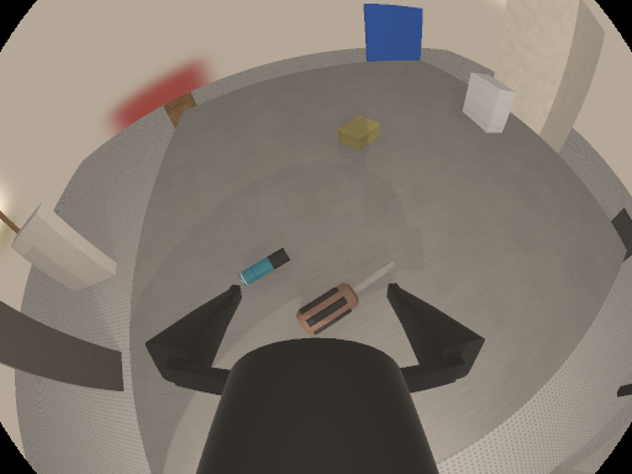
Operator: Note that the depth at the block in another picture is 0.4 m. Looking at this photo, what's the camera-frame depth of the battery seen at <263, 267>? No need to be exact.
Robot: It's roughly 0.21 m from the lens.
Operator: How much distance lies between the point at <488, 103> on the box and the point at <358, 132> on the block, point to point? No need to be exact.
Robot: Approximately 0.26 m.
